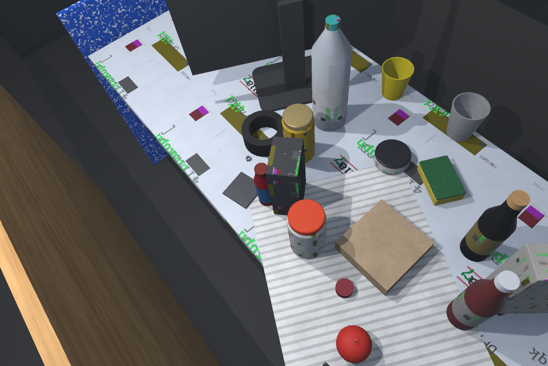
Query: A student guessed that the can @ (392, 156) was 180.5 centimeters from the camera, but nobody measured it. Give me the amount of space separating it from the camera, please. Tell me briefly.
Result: 96.8 centimeters, roughly.
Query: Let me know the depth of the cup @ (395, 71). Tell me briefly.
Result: About 108.5 centimeters from the camera.
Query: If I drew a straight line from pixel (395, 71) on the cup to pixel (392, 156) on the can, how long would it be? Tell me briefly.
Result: ~26.5 centimeters
